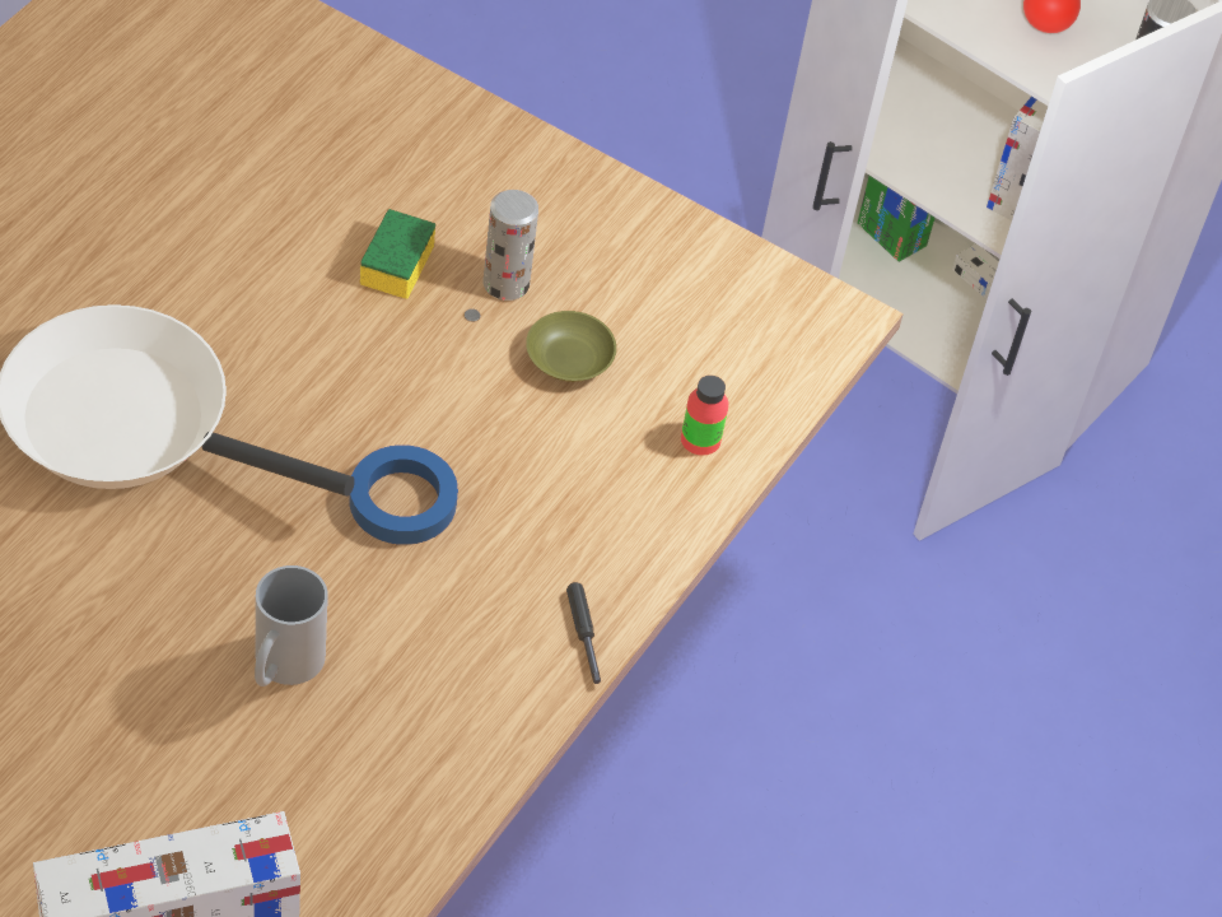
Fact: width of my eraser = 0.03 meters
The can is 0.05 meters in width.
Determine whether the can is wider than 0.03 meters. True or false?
true
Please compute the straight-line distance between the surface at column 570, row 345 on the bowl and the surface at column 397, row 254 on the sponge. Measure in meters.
0.21 meters
